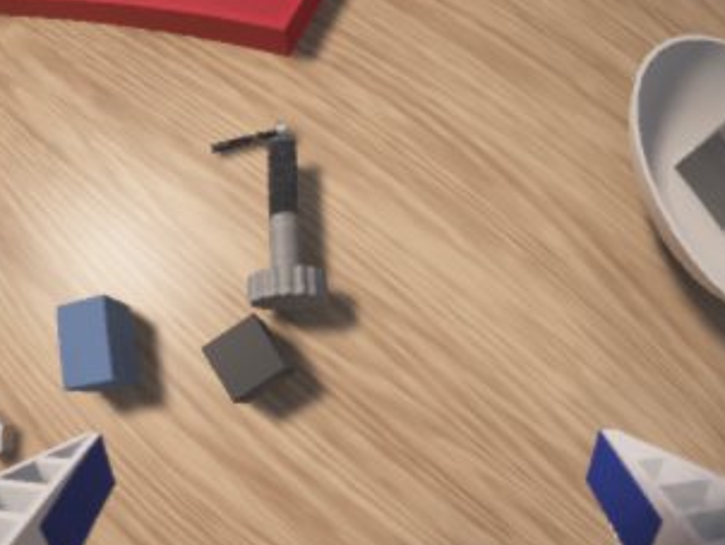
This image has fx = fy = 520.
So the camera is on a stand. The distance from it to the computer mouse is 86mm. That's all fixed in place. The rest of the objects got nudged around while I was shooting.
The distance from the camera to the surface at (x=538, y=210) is 281mm.
